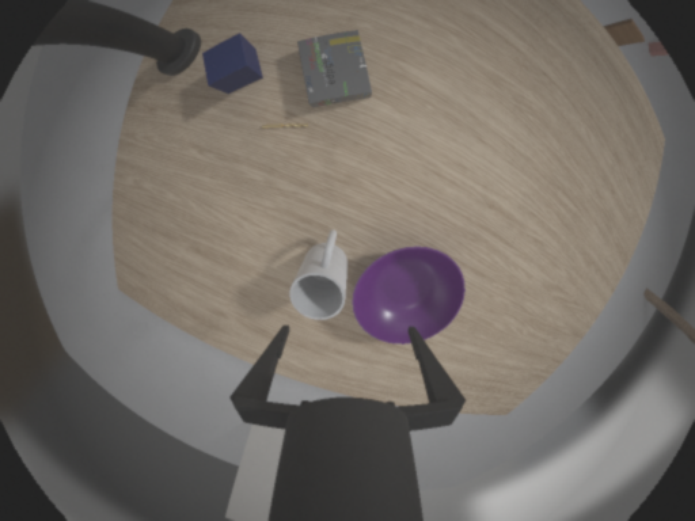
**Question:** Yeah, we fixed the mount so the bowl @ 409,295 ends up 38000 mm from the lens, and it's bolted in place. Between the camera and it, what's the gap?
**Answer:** That 38000 mm doesn't fit this picture. I'd estimate 384 mm.

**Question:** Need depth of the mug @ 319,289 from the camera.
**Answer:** About 352 mm.

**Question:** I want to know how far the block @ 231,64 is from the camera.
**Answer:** About 198 mm.

